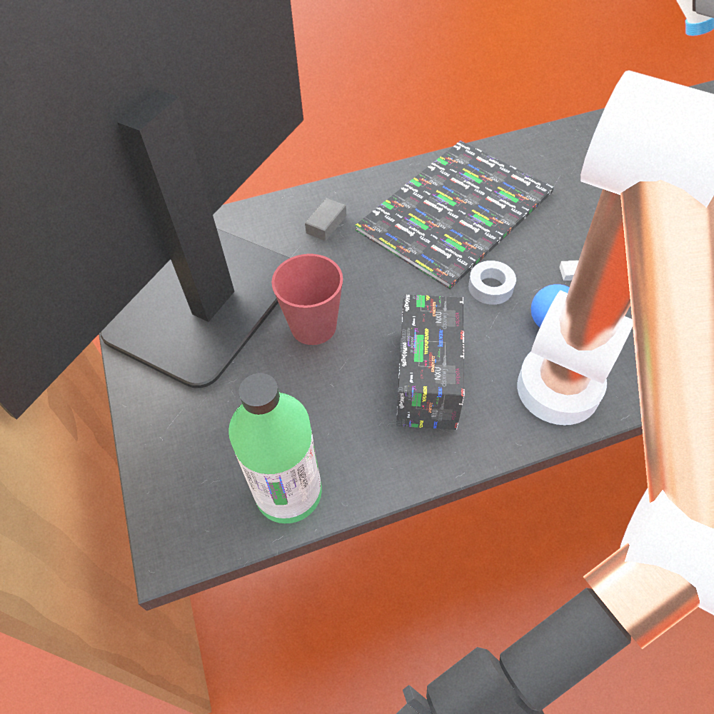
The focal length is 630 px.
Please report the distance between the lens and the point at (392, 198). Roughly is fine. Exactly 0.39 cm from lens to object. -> I think there's been a mix-up: it looks like 88 cm, not 0.39 cm.
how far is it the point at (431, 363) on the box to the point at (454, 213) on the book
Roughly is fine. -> 30 cm.
